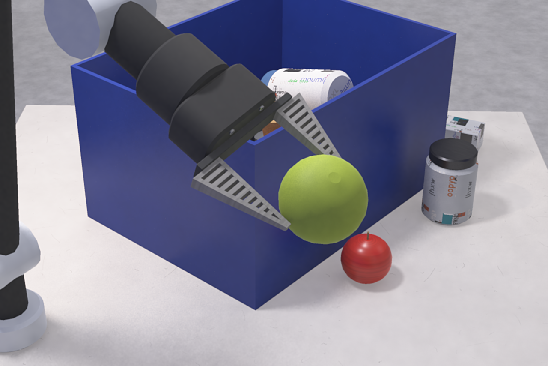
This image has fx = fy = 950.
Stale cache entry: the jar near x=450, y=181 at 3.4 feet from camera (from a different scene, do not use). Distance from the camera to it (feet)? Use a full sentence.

The camera sees the jar near x=450, y=181 at a depth of 4 feet.

